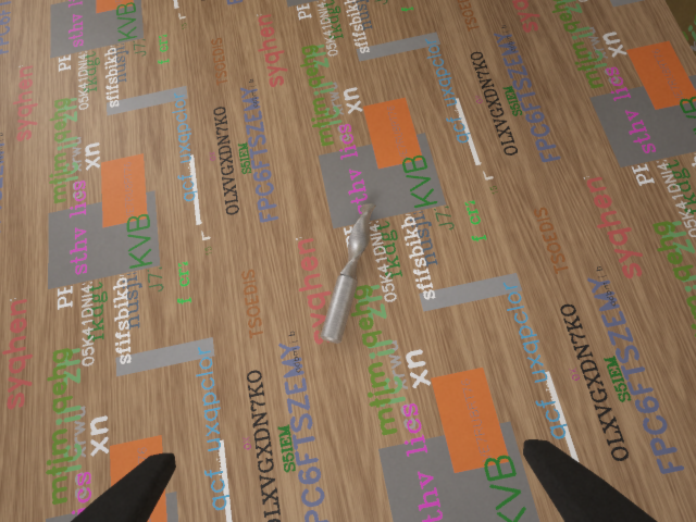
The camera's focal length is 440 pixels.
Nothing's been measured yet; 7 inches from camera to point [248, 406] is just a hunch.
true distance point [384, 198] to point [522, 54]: 6 inches.
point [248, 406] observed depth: 10 inches.
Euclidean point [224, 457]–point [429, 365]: 5 inches.
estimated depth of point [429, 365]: 10 inches.
